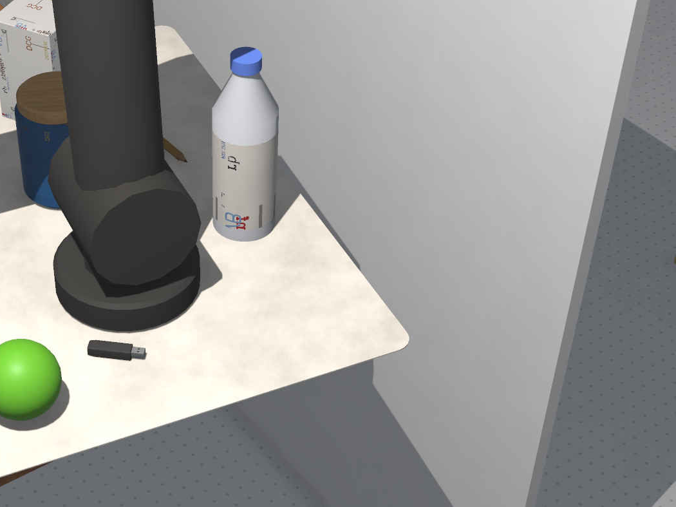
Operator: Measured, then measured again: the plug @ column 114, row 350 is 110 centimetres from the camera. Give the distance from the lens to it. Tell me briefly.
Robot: 110 centimetres, as you mentioned.
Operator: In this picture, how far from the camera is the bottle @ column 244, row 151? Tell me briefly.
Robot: The depth is 115.3 centimetres.
